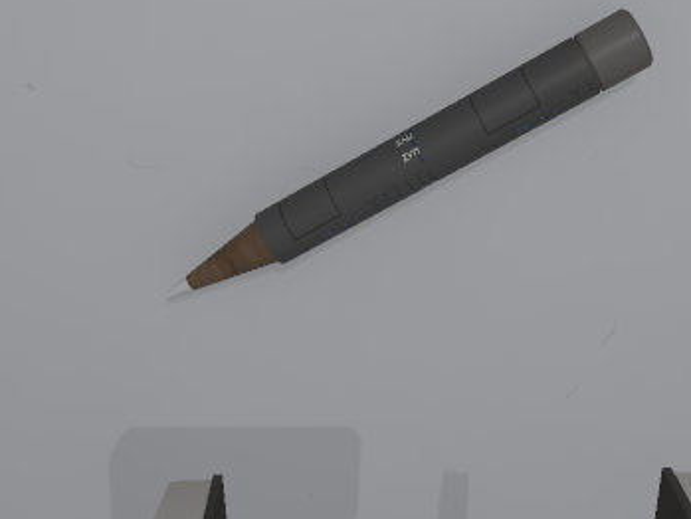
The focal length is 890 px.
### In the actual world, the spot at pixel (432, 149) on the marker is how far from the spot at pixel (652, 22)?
The straight-line distance between the spot at pixel (432, 149) on the marker and the spot at pixel (652, 22) is 6.2 cm.

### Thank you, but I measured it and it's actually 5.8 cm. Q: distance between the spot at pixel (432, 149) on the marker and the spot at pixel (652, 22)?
In the real scene, the spot at pixel (432, 149) on the marker and the spot at pixel (652, 22) are separated by 5.8 cm, point to point.

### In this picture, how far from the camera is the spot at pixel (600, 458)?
The distance from the camera to the spot at pixel (600, 458) is 25.4 cm.

